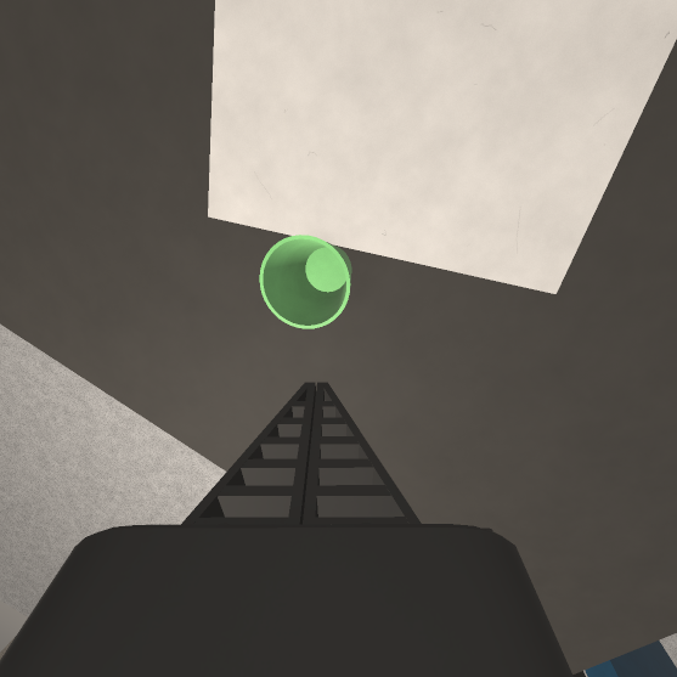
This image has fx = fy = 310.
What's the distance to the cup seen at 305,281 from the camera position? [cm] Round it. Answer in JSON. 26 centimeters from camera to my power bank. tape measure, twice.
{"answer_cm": 33}
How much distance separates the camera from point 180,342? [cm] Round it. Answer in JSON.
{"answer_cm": 40}
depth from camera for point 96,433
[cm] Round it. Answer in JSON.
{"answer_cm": 174}
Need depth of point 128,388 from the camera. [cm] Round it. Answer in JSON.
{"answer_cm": 45}
